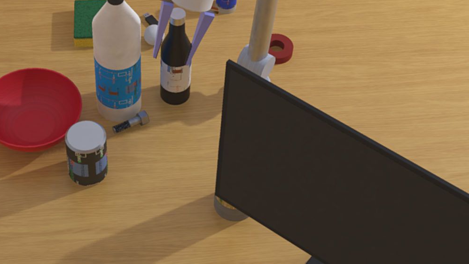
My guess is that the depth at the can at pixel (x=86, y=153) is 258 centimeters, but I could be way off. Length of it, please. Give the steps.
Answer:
Distance ~ 187.0 cm
Edges: (84, 120), (89, 185)
Size in the image = sqrt((89 - 84)**2 + (185 - 120)**2) = 65 px
Focal length ~ 1020 px
Actual size = distance * size in the image / focal length = 187.0 * 65 / 1020 = 11.9 cm
